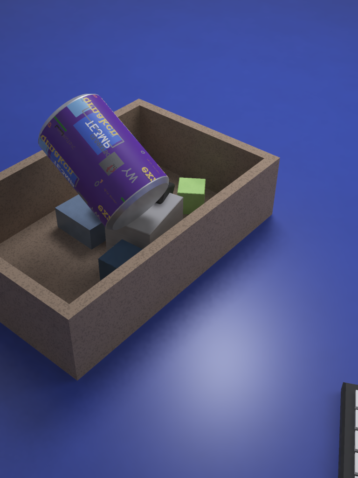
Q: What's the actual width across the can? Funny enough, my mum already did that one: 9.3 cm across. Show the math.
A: Actual span = 9.3 cm, as given
Answer: 9.3 cm
